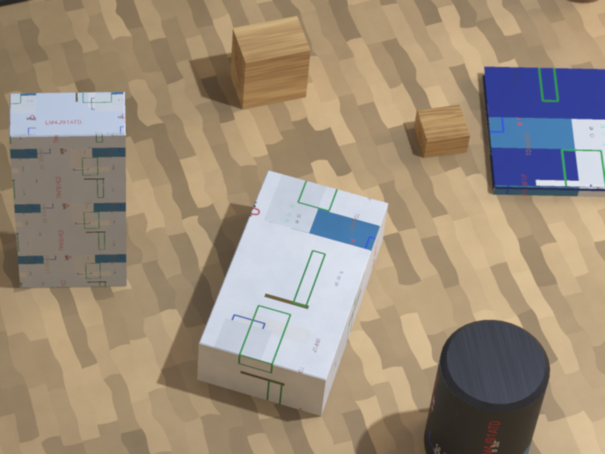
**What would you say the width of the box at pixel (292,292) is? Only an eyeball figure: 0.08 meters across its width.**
The box at pixel (292,292): about 0.1 meters.

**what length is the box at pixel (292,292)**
Somewhere around 0.17 meters.

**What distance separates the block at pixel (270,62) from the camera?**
About 1.68 meters.

